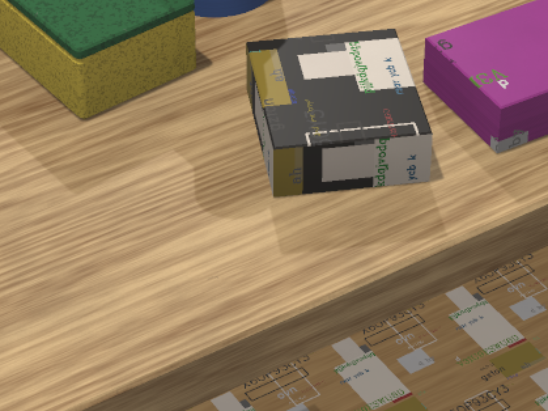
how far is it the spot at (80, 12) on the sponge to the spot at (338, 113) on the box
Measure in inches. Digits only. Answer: 5.2
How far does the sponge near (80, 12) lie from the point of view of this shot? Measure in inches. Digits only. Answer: 36.7
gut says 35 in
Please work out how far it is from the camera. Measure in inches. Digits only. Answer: 36.7
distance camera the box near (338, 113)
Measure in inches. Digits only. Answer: 35.2
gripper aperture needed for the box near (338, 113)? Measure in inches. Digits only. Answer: 2.9
